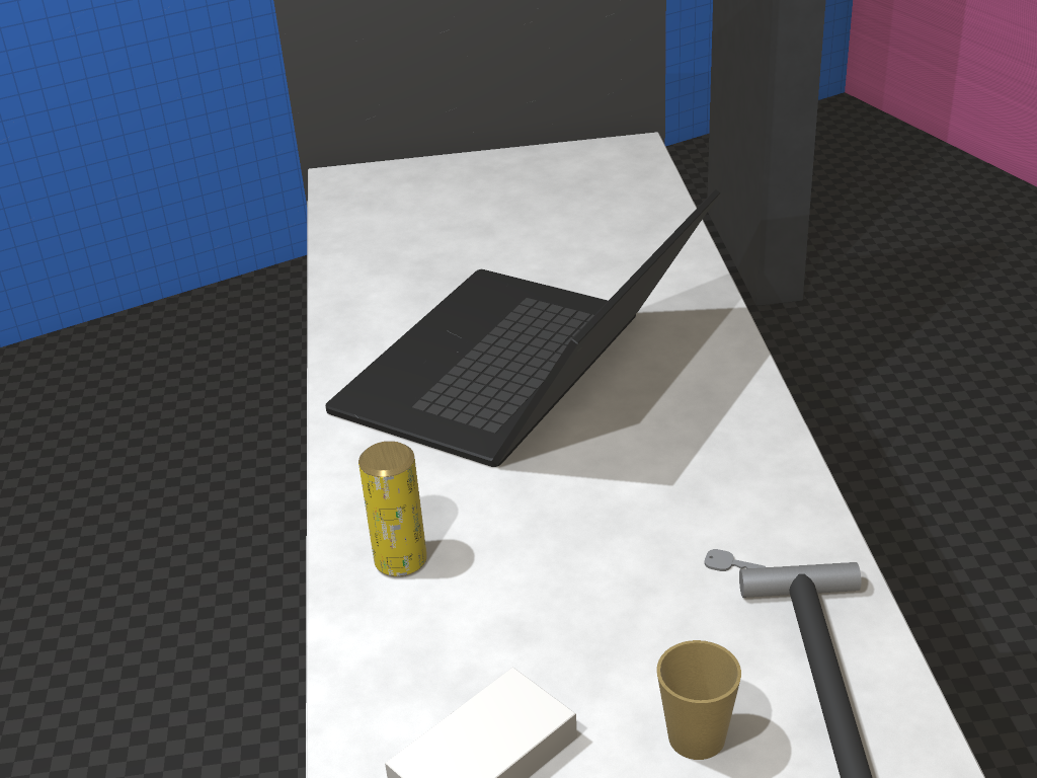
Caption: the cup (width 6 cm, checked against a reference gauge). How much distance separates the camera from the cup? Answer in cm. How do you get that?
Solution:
Real size = 6.0 cm, as given
Edges: (660, 690), (732, 708)
Size in the image = √((732 - 660)² + (708 - 690)²) = 74 px
Focal length ≈ 1360 px
Distance = focal length · real size / size in the image = 1360 · 6.0 / 74 = 110.3 cm
